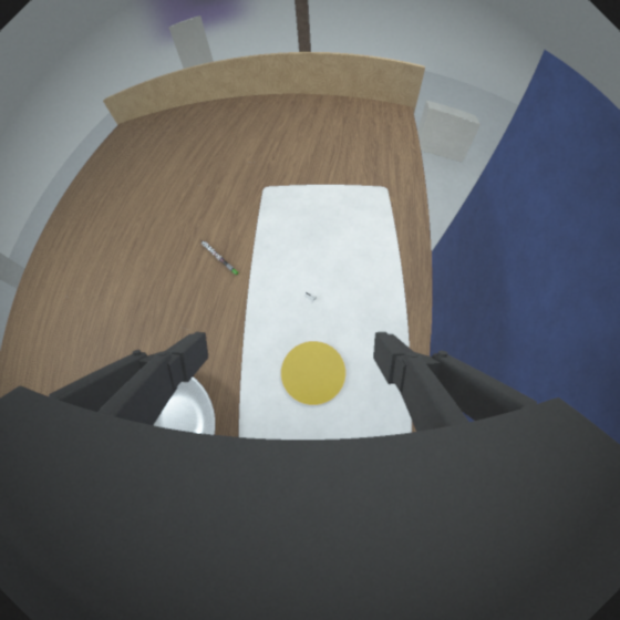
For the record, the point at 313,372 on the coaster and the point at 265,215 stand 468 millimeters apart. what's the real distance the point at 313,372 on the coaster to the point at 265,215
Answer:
468 millimeters
